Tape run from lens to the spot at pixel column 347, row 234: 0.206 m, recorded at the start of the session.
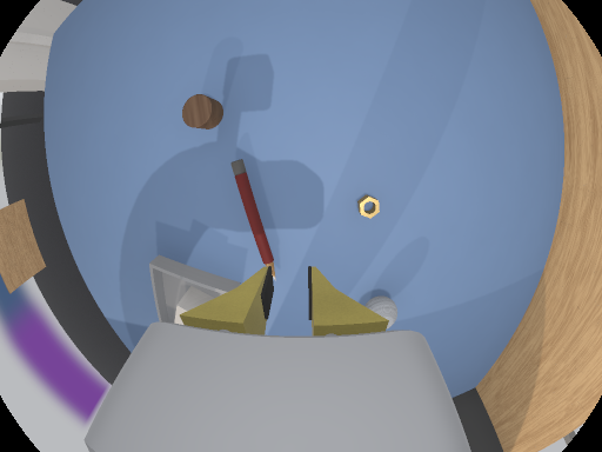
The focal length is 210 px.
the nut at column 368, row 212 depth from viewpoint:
0.192 m
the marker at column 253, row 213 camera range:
0.19 m
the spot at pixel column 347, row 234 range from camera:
0.206 m
